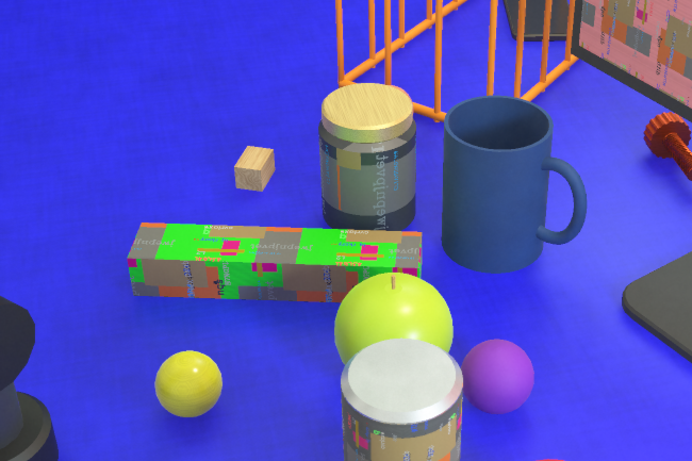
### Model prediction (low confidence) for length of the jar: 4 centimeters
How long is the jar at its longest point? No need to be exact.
about 11 centimeters

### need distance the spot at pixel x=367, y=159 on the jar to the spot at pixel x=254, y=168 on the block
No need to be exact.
about 14 centimeters

